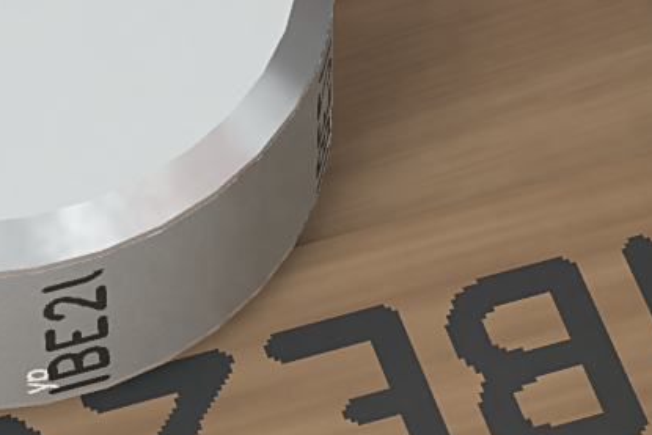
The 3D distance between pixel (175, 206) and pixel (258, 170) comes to 0.5 inches.
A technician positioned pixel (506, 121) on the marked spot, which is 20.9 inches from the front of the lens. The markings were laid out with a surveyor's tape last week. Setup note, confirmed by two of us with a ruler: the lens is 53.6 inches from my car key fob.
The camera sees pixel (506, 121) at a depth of 20.9 inches.
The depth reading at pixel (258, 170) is 19.3 inches.
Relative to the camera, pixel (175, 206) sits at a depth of 19 inches.
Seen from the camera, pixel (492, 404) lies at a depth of 19.9 inches.
